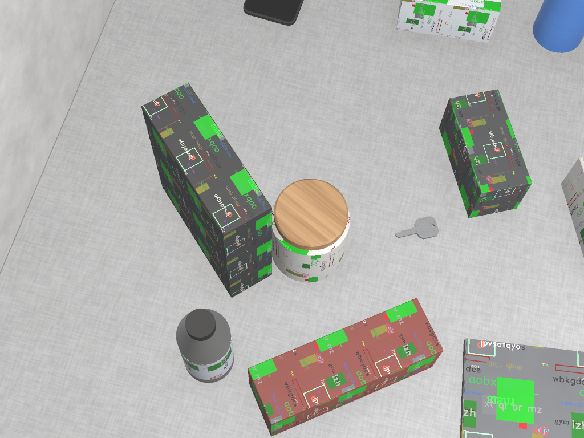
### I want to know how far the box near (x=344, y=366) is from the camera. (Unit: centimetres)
94.7

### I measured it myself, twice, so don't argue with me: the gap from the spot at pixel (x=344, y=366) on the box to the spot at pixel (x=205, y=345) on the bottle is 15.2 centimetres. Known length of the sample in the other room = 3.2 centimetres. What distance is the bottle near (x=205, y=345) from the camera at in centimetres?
92.7

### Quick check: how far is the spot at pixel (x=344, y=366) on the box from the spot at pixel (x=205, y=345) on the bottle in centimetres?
15.2

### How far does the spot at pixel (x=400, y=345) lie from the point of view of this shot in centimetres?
97.5

